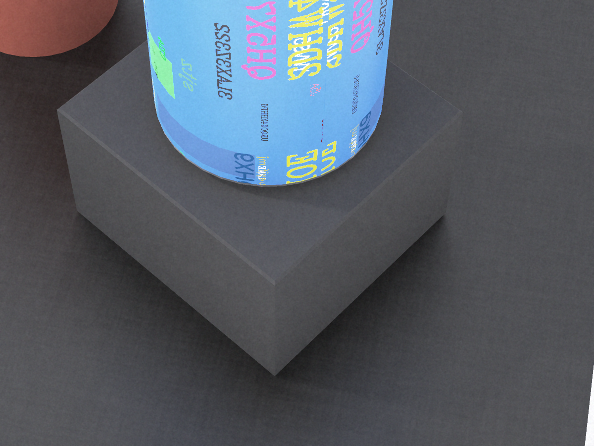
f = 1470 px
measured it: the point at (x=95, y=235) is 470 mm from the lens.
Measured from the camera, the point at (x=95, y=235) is 470 mm away.
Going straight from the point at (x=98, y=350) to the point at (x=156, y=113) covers 76 mm.
